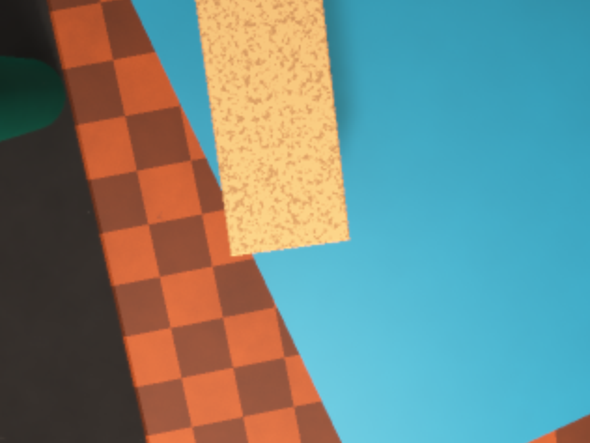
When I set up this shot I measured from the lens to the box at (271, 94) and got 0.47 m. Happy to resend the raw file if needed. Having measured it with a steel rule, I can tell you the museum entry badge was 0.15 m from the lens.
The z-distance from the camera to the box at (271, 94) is 0.47 m.
